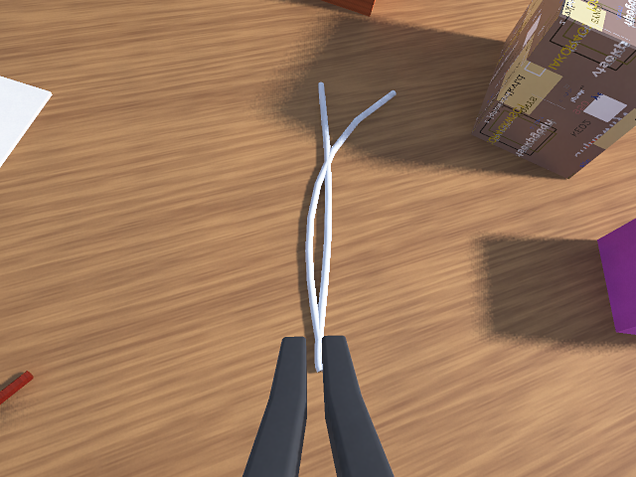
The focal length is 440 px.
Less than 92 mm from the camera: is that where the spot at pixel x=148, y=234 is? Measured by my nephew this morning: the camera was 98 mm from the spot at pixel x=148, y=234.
No.
